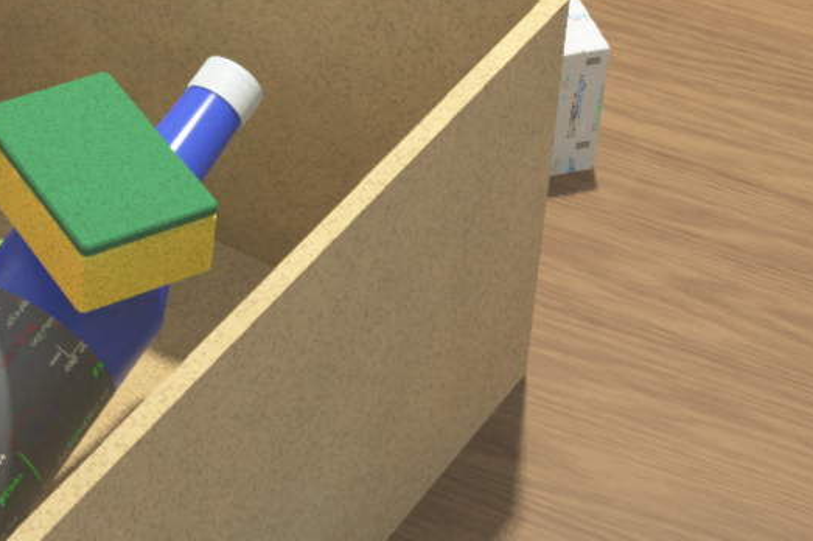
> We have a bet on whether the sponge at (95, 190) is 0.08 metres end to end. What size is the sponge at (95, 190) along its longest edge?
0.1 metres
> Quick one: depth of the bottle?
0.997 metres
